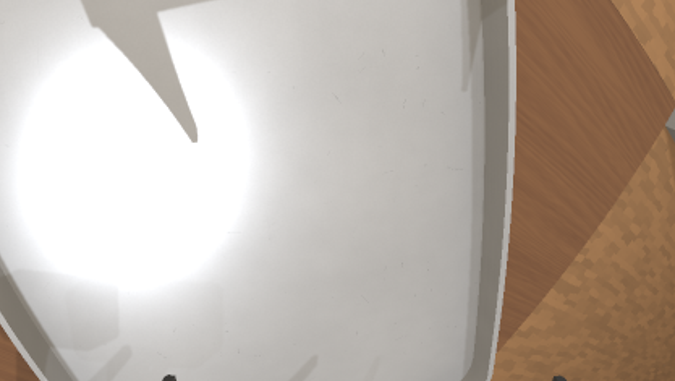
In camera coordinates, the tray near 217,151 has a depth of 168 mm.
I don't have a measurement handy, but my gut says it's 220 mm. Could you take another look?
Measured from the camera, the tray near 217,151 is 168 mm away.
